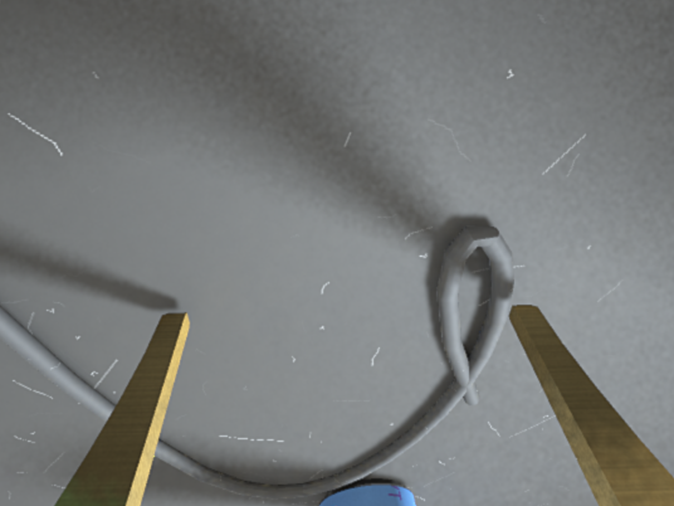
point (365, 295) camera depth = 0.145 m.
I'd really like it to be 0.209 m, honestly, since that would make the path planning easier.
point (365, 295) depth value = 0.145 m.
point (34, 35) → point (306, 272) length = 0.083 m.
